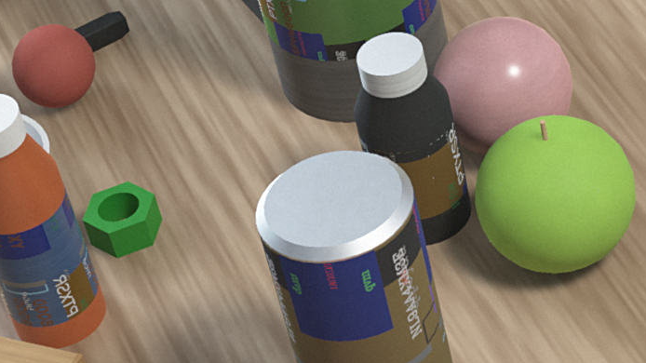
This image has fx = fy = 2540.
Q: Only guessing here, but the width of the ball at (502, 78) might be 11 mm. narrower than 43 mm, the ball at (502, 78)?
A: No.
